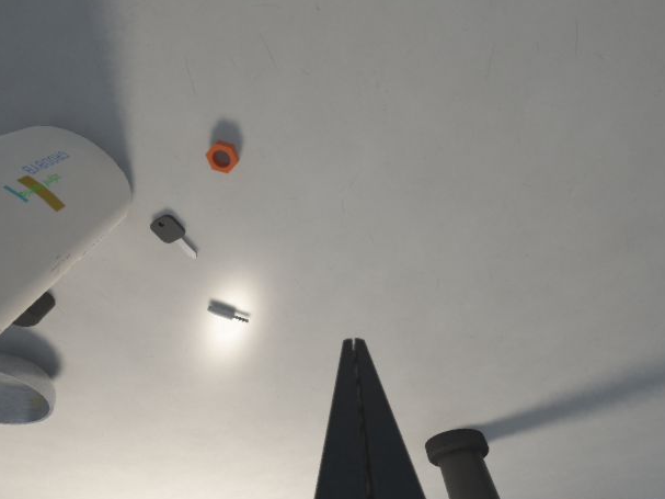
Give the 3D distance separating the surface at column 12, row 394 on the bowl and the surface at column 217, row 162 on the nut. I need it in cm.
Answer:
35.2 cm.
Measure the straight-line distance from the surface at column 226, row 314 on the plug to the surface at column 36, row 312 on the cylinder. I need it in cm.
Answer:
13.9 cm.
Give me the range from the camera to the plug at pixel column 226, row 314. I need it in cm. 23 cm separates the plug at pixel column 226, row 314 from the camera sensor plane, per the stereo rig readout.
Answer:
23 cm.
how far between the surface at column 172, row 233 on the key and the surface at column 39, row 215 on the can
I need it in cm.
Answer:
7.5 cm.
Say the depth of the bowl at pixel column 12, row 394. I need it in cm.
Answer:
27.2 cm.
